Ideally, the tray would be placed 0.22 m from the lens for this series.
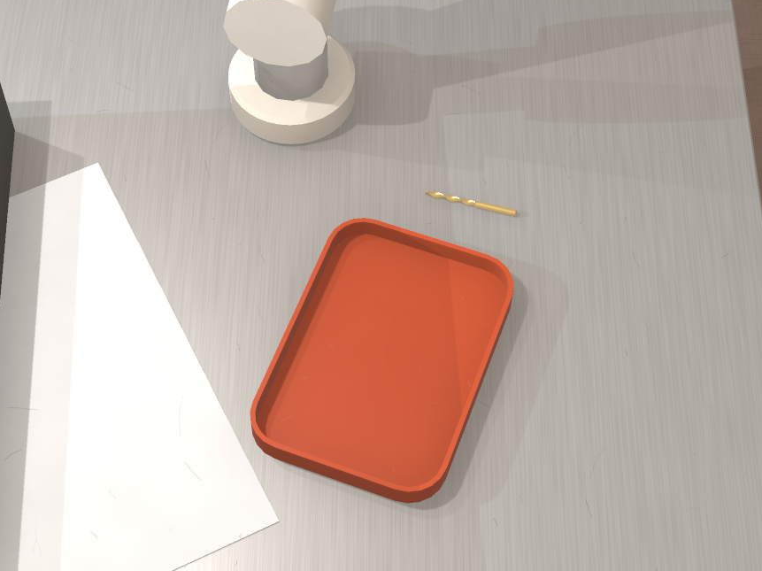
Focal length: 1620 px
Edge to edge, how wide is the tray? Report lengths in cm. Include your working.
Distance ≈ 124.2 cm
Edges: (289, 321), (477, 393)
Size in pixels = √((477 − 289)² + (393 − 321)²) = 201 px
Physical size = distance × size in pixels ÷ focal length = 124.2 × 201 ÷ 1620 = 15.4 cm
